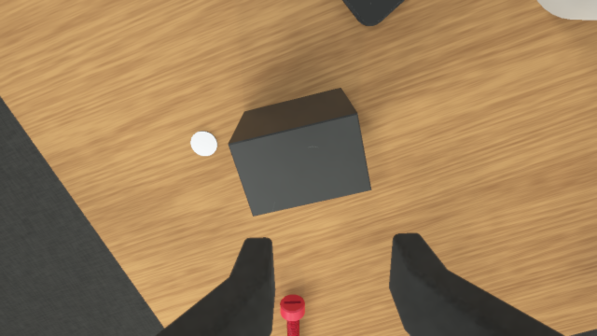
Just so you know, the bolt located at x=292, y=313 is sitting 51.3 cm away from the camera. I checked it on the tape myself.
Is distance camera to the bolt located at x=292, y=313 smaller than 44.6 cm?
No.
